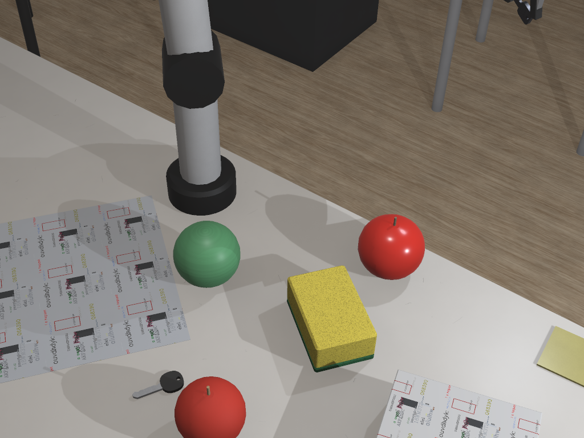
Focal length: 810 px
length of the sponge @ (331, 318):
10cm
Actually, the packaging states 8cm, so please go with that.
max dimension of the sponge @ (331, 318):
8cm
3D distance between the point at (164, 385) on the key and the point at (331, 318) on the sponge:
14cm
